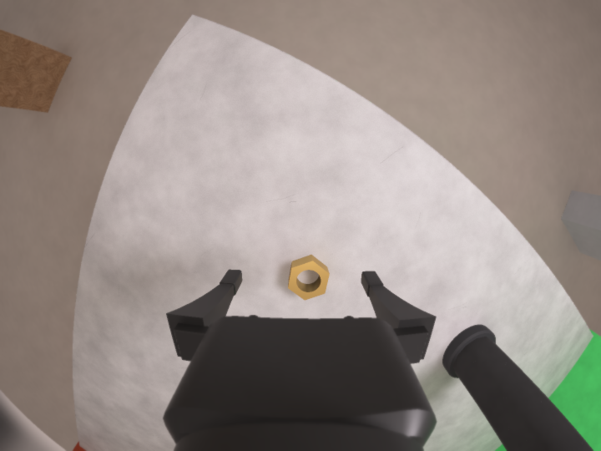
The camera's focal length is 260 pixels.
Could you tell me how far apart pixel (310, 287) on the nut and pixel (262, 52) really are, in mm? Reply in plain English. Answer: I get 253 mm.
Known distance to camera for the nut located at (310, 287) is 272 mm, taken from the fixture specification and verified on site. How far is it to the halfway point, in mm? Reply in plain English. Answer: That would be 136 mm.
